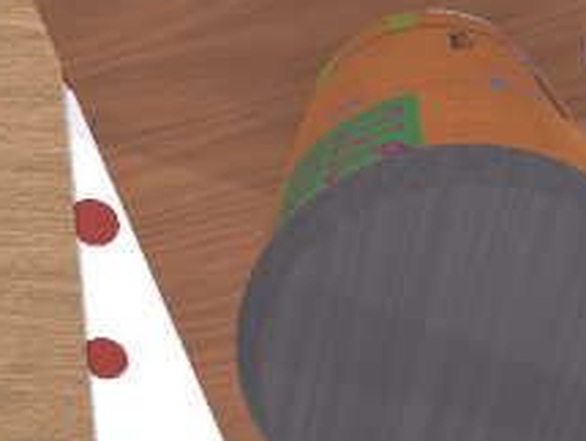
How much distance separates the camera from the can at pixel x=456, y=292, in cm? approximately 11 centimetres
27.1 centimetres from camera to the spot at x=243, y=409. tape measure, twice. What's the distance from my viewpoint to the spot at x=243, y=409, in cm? 27.1 centimetres
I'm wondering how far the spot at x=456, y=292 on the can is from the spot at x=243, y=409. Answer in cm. approximately 17.3 centimetres
